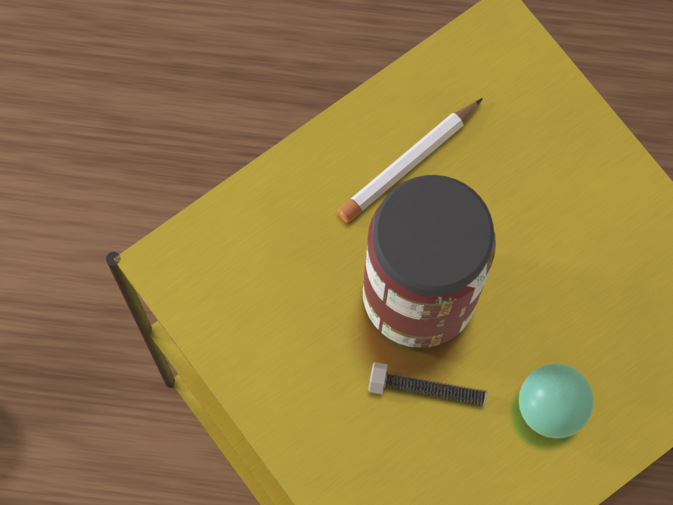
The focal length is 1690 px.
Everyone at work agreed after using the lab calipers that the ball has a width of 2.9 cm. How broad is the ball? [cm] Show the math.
Physical span ≈ 2.9 cm (as stated)
Answer: 2.9 cm
